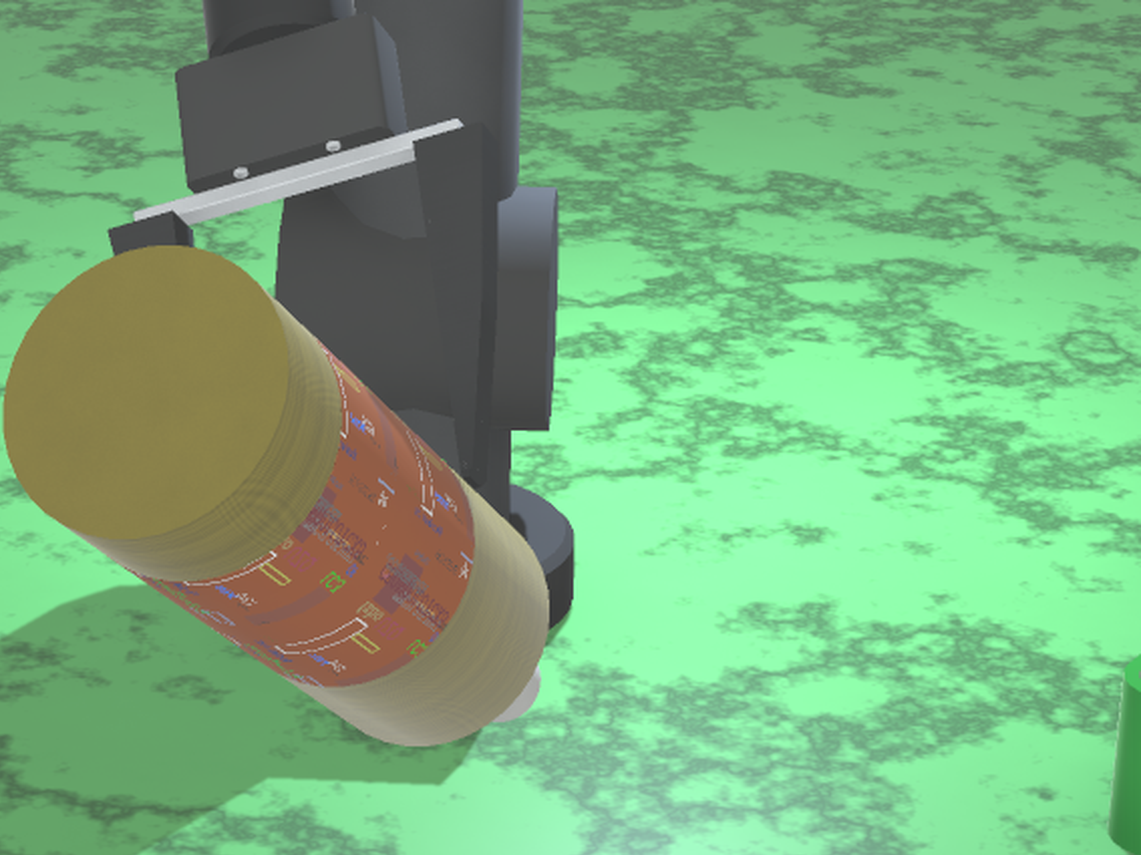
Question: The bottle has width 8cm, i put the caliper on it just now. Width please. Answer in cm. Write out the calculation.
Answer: Actual size ≈ 8.0 cm, as given
No estimate is needed, so the answer is 8.0 cm.
